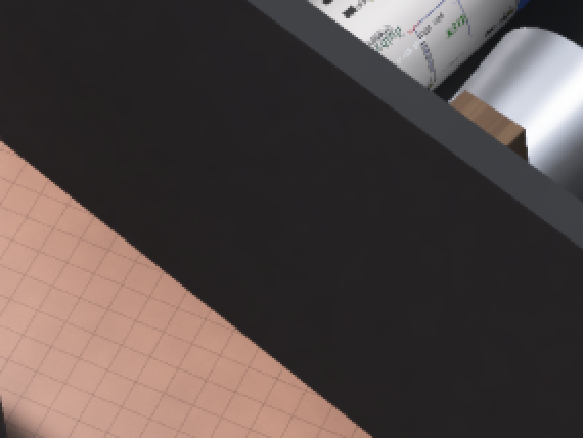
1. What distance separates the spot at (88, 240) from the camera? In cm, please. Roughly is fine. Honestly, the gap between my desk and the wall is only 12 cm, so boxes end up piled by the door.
The spot at (88, 240) sits about 99 cm away.
